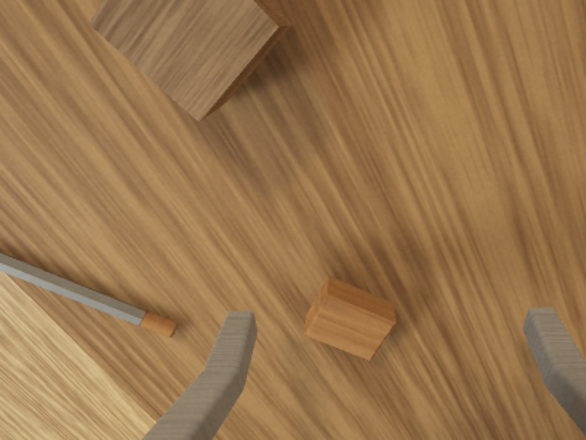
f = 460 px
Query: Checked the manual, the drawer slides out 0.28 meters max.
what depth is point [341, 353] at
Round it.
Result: I'd say 0.2 meters.
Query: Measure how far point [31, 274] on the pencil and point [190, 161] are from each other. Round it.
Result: Roughly 0.08 meters.
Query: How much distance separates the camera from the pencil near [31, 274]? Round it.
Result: Estimated at 0.19 meters.
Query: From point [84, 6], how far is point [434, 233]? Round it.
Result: Straight line: 0.14 meters.
